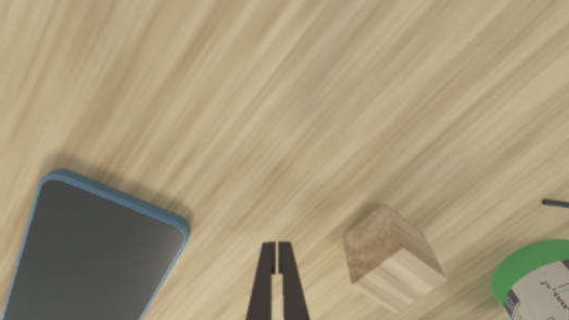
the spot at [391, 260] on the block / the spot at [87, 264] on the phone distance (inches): 6
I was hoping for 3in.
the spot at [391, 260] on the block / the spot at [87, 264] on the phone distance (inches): 6
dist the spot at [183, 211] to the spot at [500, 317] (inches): 8
